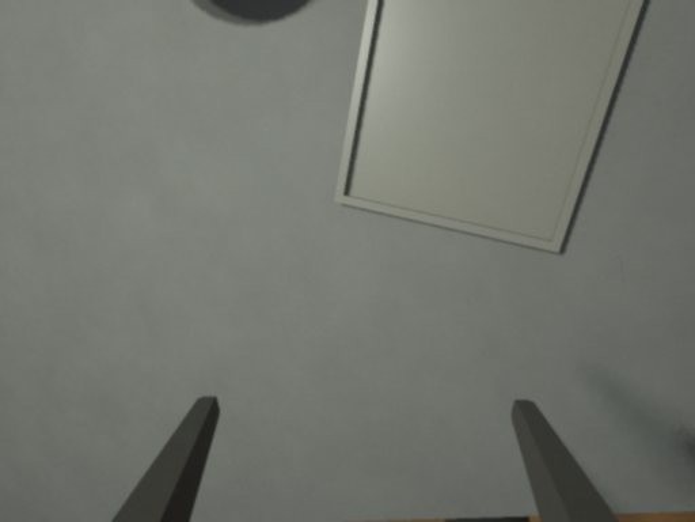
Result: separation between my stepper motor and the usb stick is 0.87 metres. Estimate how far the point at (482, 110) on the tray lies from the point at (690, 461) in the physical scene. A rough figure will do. 0.33 metres
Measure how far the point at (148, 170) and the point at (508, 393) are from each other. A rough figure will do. 0.4 metres
